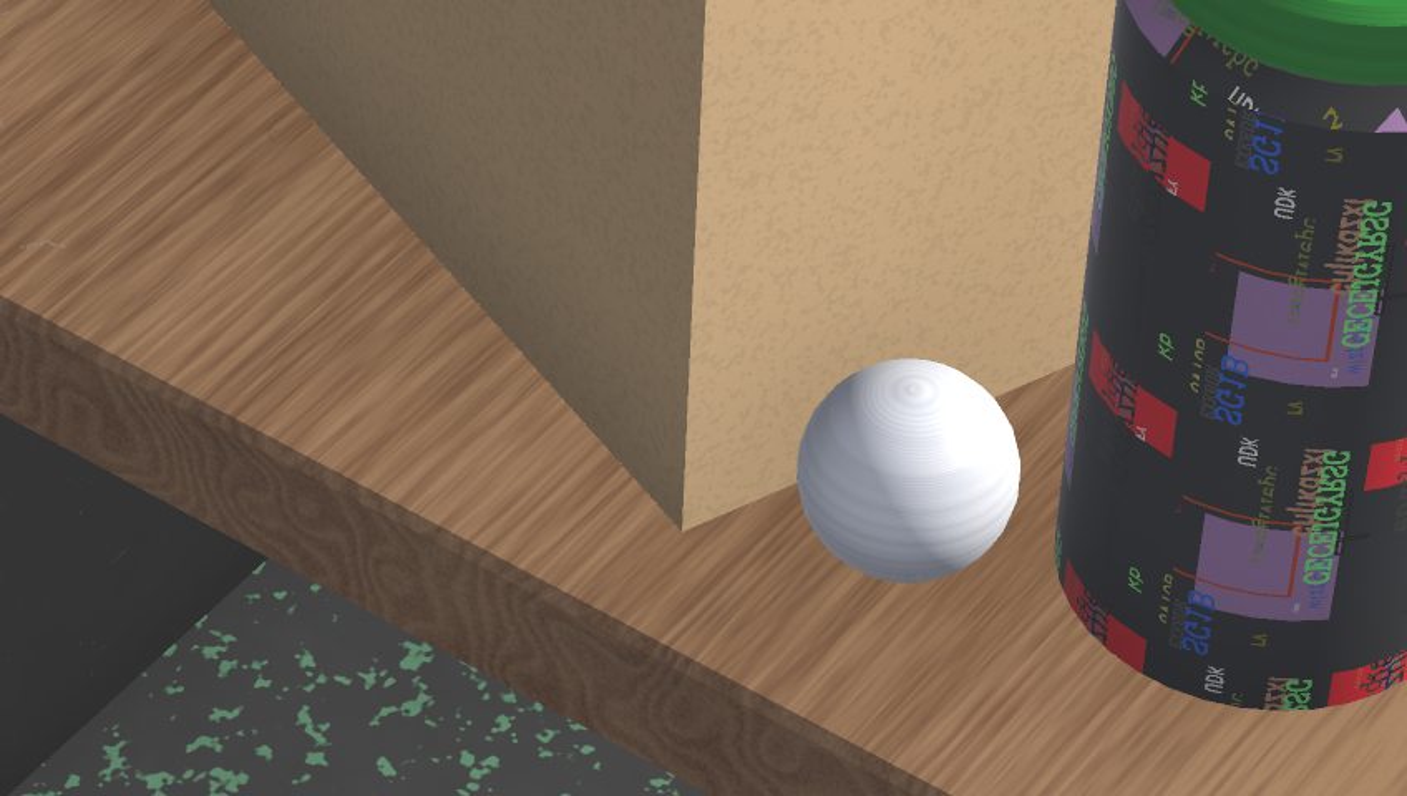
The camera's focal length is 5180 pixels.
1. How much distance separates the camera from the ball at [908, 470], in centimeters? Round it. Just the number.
86
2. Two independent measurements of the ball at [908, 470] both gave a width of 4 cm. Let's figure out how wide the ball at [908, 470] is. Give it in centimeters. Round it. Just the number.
4
